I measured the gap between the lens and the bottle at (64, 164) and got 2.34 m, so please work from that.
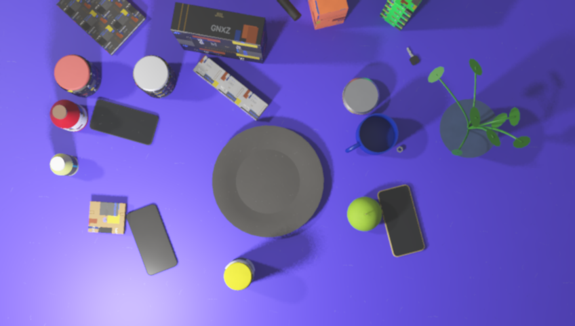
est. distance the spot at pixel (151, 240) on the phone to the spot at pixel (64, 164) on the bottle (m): 0.27
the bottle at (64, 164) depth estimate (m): 2.34
